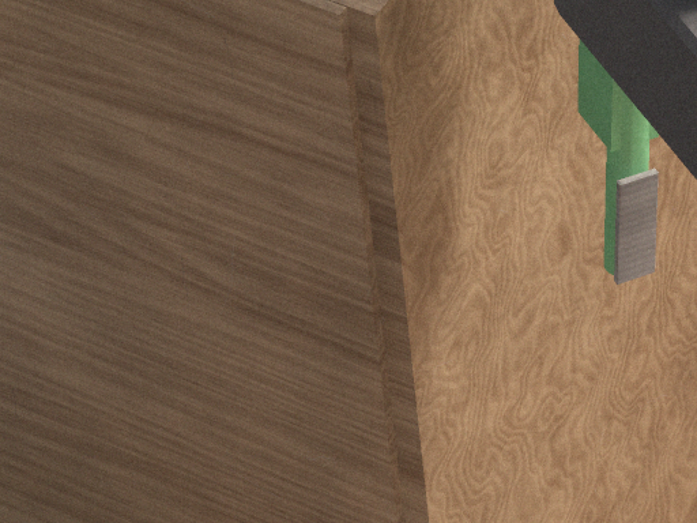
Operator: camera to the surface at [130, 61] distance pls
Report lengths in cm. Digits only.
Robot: 125
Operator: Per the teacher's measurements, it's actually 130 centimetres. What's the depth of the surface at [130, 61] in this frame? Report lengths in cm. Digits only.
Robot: 130
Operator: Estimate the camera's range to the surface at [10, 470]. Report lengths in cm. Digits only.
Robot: 149
